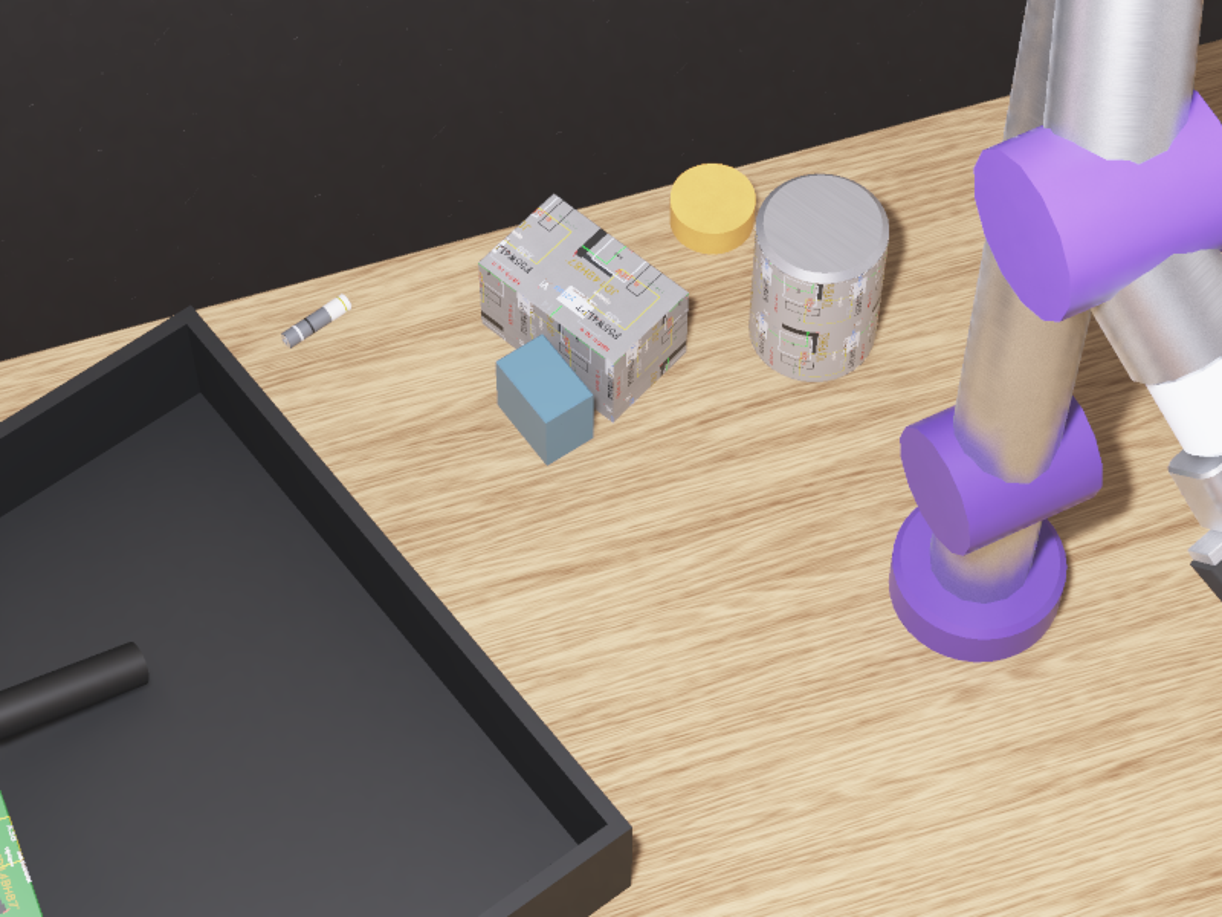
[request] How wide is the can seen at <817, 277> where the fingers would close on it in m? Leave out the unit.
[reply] 0.07
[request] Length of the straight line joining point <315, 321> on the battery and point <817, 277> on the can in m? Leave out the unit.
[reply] 0.3
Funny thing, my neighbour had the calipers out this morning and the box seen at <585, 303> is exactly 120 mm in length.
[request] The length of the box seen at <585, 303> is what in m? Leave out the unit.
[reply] 0.12
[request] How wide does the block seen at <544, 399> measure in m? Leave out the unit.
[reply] 0.07
